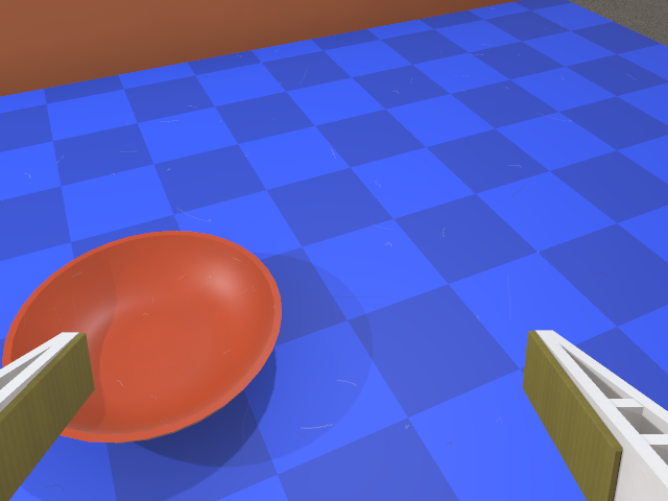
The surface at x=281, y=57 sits 47.5cm from the camera.
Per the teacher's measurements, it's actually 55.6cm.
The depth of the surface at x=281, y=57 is 55.6cm.
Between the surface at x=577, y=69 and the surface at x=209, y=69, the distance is 35.3cm.
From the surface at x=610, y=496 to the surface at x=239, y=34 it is 54.5cm.
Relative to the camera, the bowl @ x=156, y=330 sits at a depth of 29.8cm.
